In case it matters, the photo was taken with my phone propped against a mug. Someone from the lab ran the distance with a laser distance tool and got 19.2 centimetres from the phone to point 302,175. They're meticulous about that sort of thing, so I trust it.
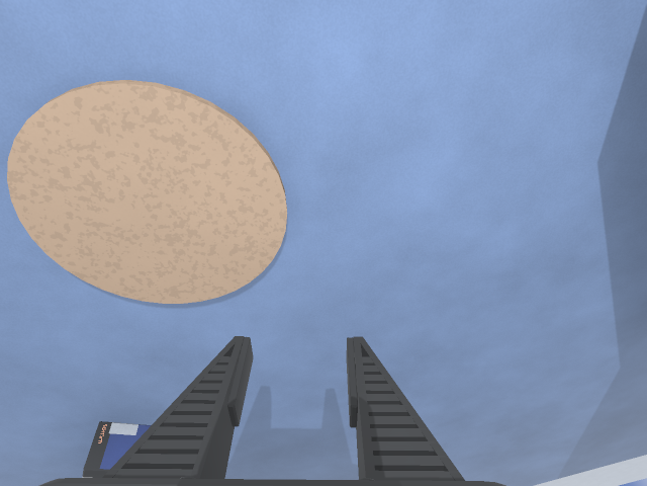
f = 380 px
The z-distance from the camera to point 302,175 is 19.2 centimetres.
